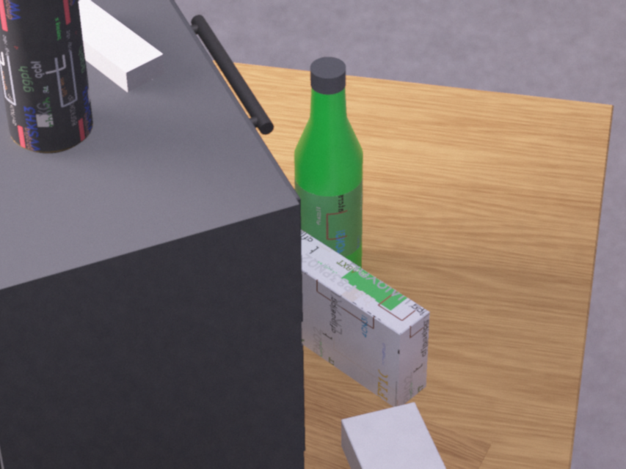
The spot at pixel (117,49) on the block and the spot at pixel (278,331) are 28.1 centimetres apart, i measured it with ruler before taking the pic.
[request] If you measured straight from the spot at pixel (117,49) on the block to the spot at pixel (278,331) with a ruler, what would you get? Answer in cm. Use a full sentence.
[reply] Between the spot at pixel (117,49) on the block and the spot at pixel (278,331), the distance is 28.1 centimetres.
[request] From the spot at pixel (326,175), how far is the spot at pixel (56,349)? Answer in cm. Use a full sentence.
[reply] As the crow flies, the spot at pixel (326,175) to the spot at pixel (56,349) is 64.3 centimetres.
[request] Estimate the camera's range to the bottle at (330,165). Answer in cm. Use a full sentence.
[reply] In camera coordinates, the bottle at (330,165) has a depth of 199.2 centimetres.
